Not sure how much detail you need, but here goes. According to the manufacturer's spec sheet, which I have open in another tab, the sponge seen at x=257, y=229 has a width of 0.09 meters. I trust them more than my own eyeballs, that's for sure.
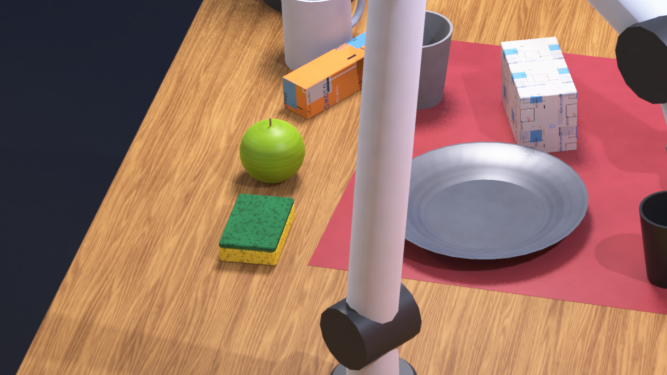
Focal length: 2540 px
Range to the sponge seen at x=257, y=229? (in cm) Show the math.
Physical size ≈ 9.0 cm (as stated)
Edges: (225, 226), (288, 232)
Size in the image = √((288 - 225)² + (232 - 226)²) = 63 px
Distance from the camera = focal length × physical size / size in the image = 2540 × 9.0 / 63 = 362.9 cm
